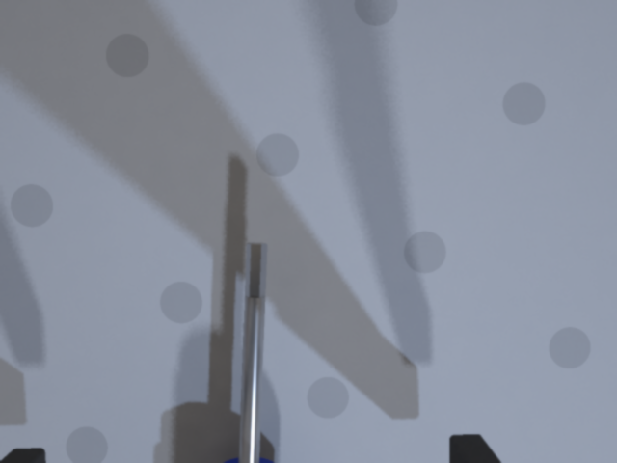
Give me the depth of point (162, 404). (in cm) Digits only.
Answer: 10.8
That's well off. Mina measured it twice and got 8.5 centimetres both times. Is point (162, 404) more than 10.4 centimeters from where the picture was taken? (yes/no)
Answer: No.
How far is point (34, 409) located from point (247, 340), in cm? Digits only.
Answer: 4
